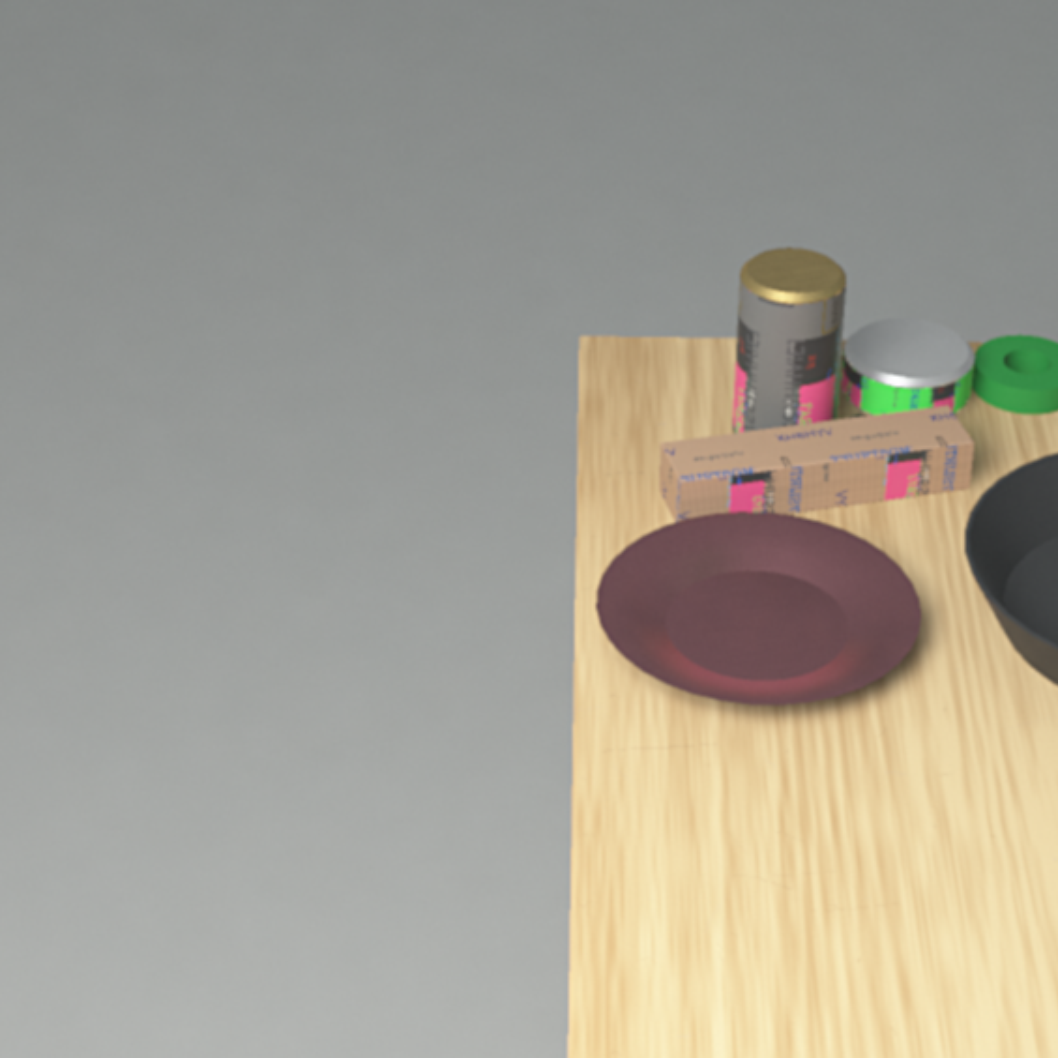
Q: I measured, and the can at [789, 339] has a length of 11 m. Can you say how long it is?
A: It looks closer to 0.11 m, so I'd double-check that 11 m.
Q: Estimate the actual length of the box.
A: 0.2 m.
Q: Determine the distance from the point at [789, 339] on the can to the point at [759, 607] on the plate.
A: I'd say 0.18 m.
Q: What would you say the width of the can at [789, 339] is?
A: My estimate is 0.06 m.
